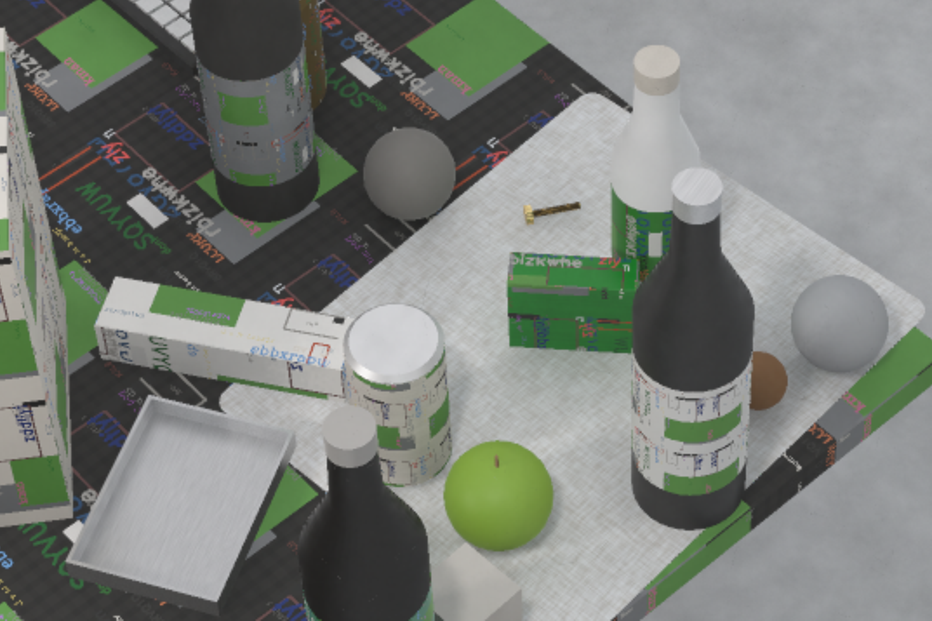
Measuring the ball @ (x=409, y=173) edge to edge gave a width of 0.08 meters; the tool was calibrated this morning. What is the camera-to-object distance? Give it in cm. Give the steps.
Physical size ≈ 8.0 cm (as stated)
Endpoints: (364, 173), (454, 173)
Apparent size = 454 − 364 = 90 px
Focal length ≈ 2870 px
Depth = focal length × physical size ÷ apparent size = 2870 × 8.0 ÷ 90 = 255.1 cm
